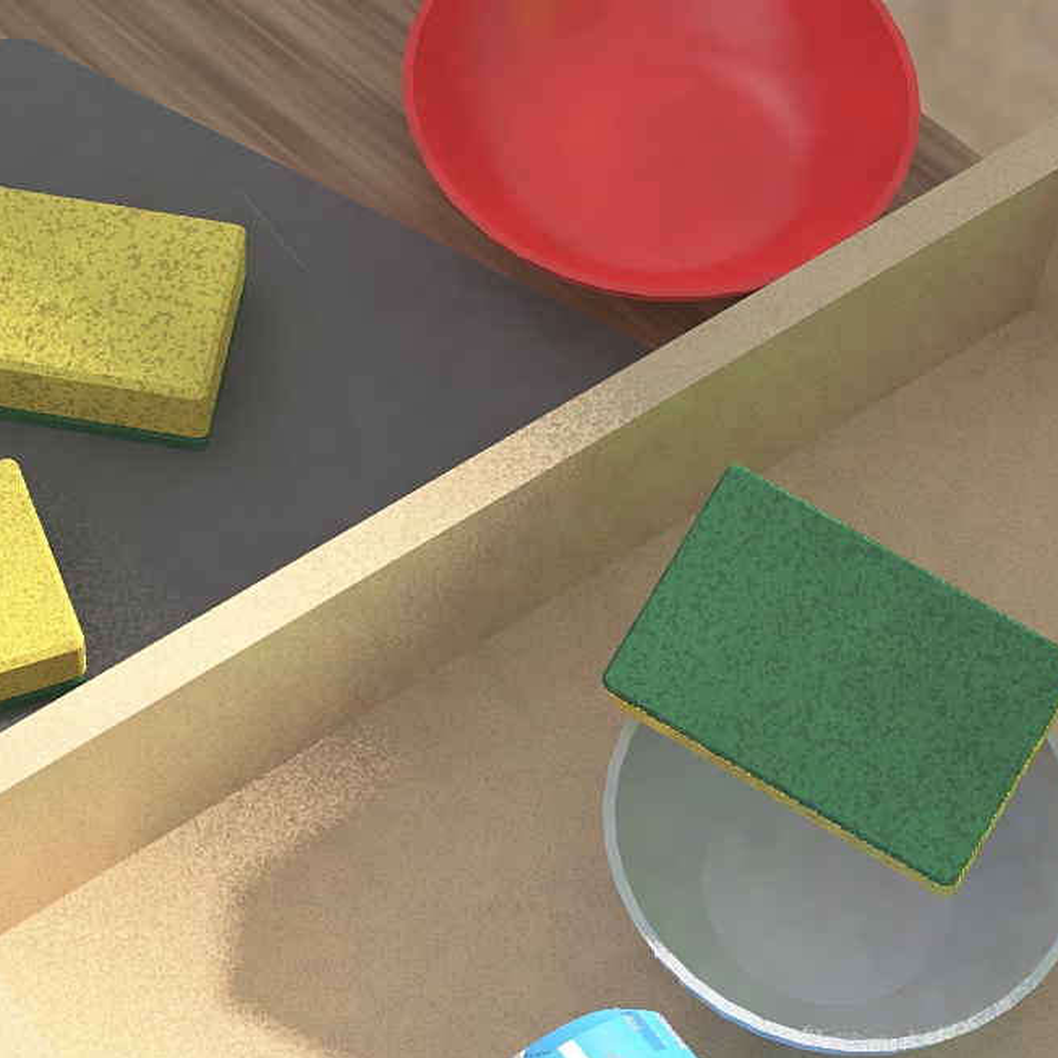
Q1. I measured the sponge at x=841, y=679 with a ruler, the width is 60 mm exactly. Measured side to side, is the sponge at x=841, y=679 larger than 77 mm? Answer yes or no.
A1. No

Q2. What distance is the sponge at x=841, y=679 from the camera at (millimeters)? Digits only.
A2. 757

